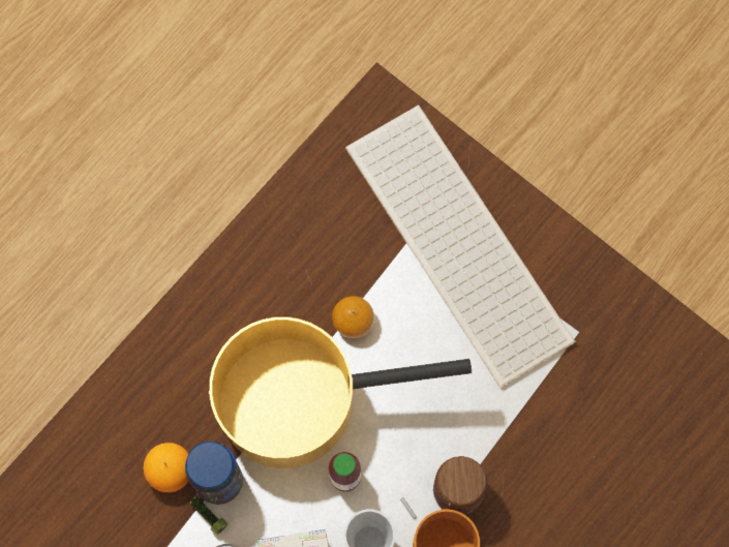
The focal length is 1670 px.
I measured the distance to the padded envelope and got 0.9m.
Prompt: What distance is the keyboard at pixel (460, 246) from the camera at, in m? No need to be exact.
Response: 2.5

